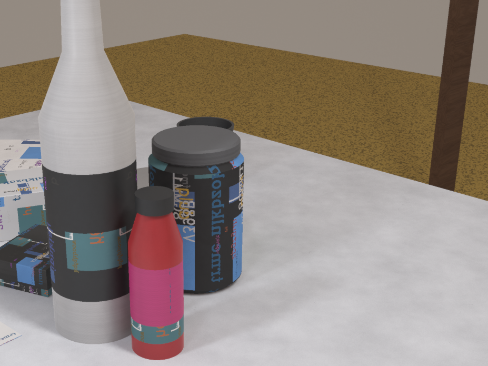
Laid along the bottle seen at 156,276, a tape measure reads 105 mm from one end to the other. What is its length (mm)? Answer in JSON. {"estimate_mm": 105}
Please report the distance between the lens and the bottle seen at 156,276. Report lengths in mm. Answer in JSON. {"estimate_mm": 434}
